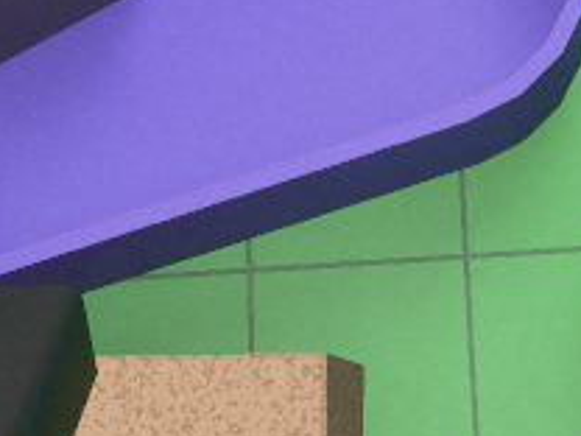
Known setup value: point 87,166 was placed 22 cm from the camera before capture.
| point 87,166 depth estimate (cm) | 22 |
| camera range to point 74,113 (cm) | 22.2 |
